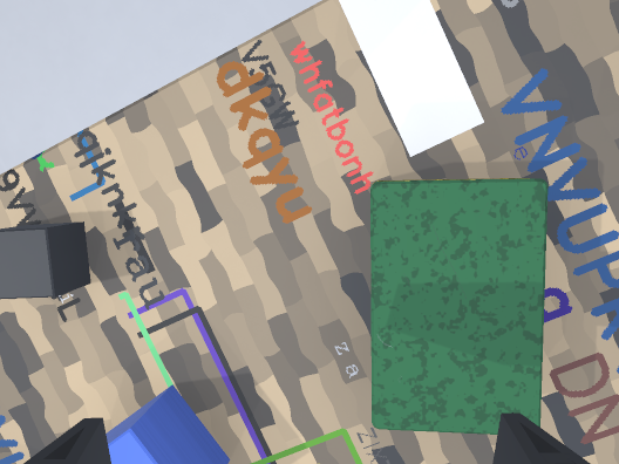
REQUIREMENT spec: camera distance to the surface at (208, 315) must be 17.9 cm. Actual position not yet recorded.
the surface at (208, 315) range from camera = 23.2 cm.
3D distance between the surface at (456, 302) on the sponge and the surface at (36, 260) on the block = 16.3 cm.
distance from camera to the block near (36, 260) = 20.8 cm.
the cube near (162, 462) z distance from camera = 19.8 cm.
